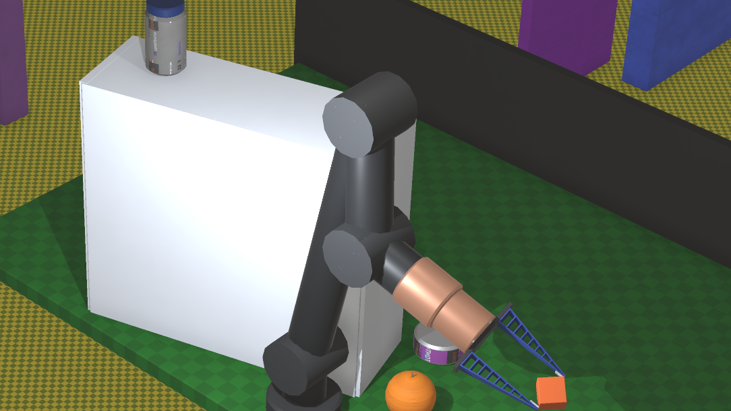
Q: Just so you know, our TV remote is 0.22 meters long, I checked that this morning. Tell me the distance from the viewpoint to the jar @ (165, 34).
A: Approx. 2.89 meters
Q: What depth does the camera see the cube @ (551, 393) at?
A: Approx. 2.59 meters
